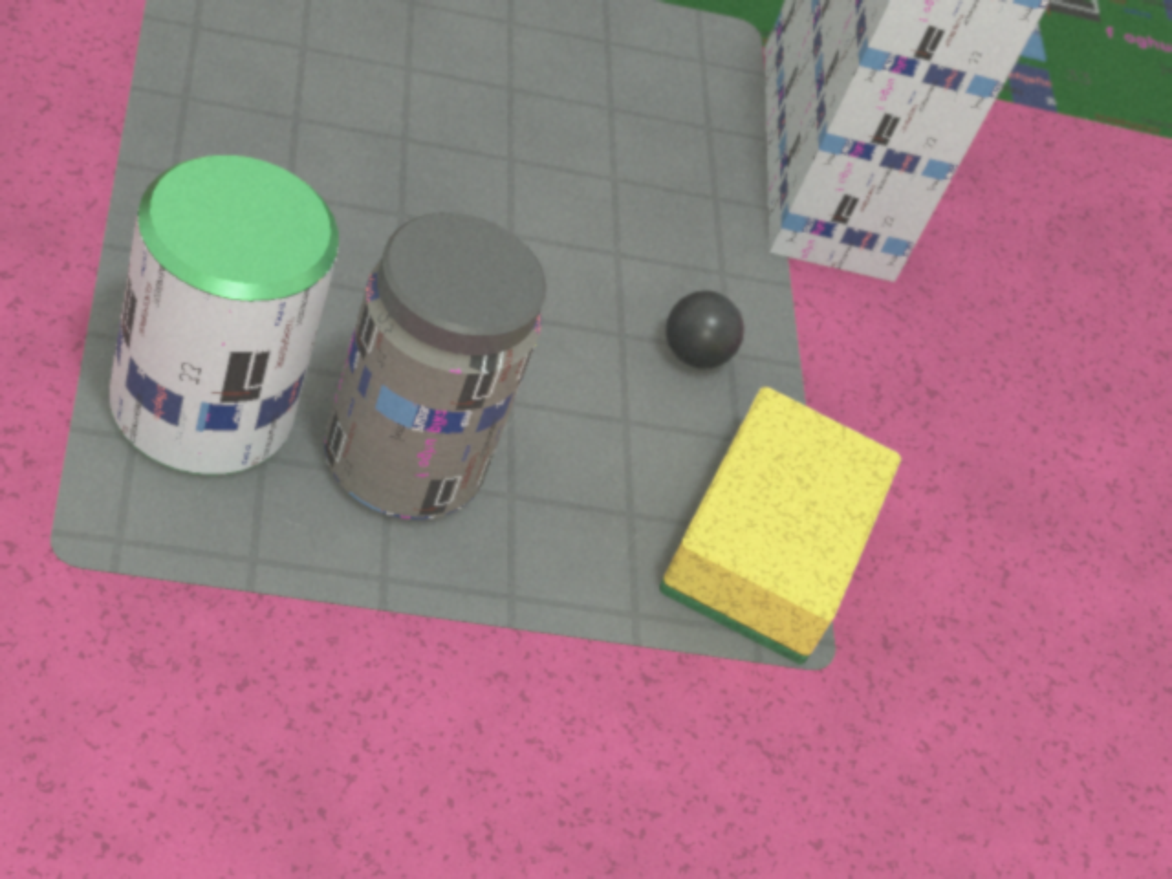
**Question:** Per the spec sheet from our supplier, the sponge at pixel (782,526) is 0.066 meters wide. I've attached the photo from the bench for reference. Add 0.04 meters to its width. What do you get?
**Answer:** 0.106 meters.

